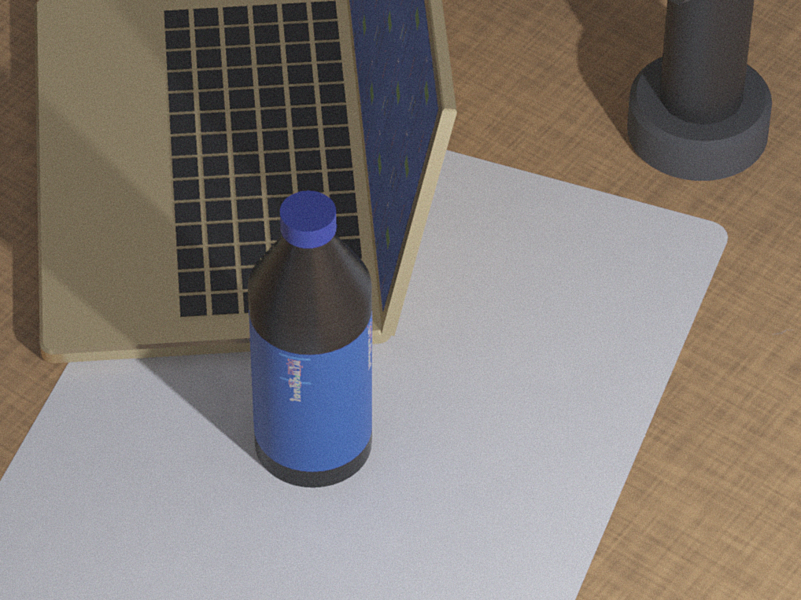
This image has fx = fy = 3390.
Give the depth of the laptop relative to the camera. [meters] 2.1
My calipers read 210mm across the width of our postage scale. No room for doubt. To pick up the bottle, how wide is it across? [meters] 0.07
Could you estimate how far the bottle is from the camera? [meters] 1.85
